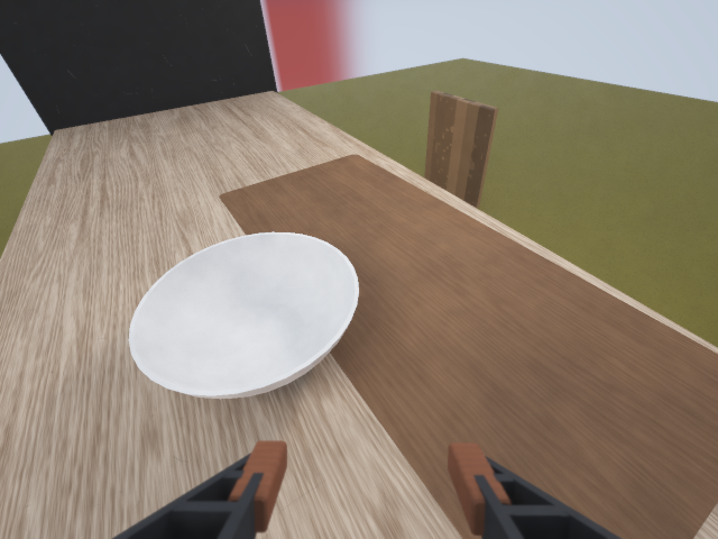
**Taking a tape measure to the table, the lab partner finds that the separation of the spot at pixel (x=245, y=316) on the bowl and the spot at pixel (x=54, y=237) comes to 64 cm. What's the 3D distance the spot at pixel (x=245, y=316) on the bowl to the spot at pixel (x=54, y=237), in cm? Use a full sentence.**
The straight-line distance between the spot at pixel (x=245, y=316) on the bowl and the spot at pixel (x=54, y=237) is 64 centimeters.

